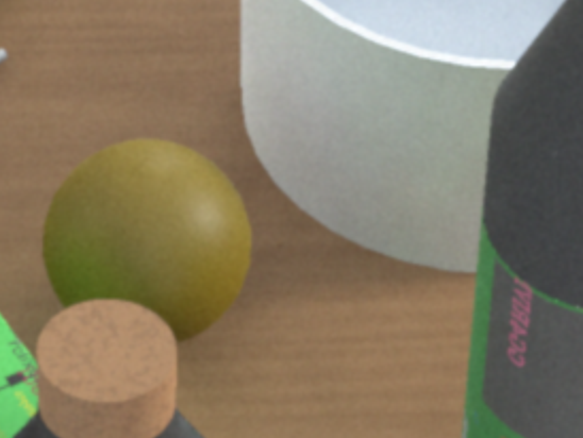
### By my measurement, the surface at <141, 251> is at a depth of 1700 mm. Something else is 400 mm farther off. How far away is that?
2100 mm

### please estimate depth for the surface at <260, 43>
1797 mm

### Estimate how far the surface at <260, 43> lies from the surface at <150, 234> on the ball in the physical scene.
139 mm

